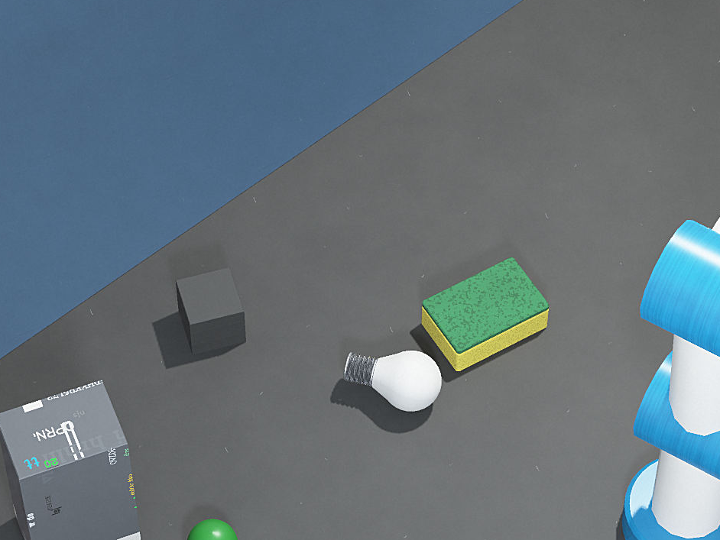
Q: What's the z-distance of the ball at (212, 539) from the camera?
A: 225 centimeters
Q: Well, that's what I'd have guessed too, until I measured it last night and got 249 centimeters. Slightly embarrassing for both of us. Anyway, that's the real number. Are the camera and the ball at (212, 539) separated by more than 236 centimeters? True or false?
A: true
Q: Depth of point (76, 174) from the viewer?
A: 384 centimeters
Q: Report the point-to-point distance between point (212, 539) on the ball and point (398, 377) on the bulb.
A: 24 centimeters
